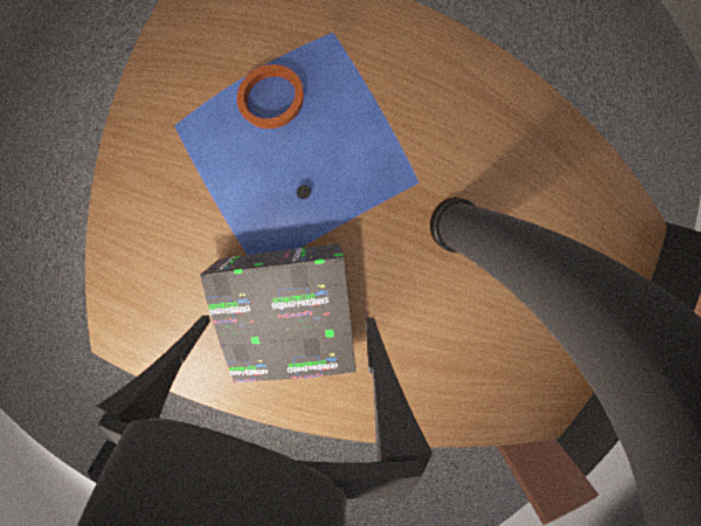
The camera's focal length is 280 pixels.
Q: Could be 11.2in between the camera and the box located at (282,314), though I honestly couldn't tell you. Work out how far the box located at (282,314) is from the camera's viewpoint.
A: 14.7in
